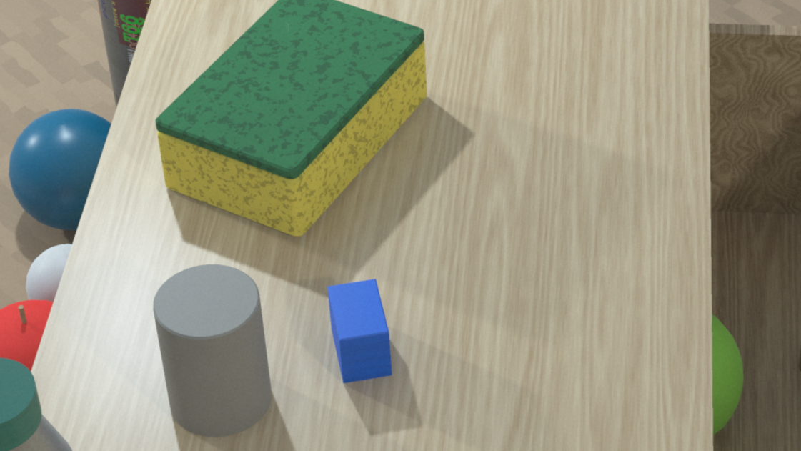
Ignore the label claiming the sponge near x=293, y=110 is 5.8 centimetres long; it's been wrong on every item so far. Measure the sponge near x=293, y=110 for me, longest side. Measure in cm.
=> 11.9
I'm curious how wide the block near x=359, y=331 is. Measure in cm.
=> 2.1
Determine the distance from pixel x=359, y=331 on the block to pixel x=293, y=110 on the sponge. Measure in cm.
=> 12.5
